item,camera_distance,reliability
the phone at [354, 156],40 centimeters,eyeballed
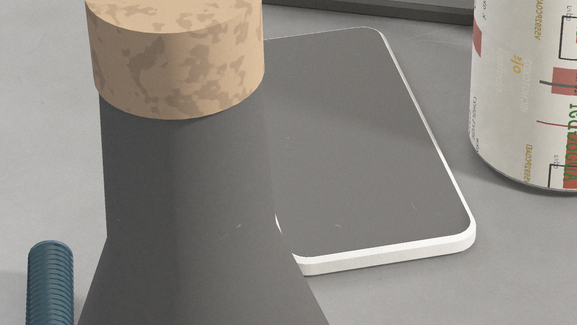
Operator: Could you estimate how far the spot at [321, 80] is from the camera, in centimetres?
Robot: Maybe 65.7 centimeters.
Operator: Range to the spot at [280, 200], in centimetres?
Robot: I'd estimate 59.4 centimeters.
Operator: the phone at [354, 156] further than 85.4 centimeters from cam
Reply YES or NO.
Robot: NO
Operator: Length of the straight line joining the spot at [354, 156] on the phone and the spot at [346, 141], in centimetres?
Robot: About 1.1 centimeters, straight-line.
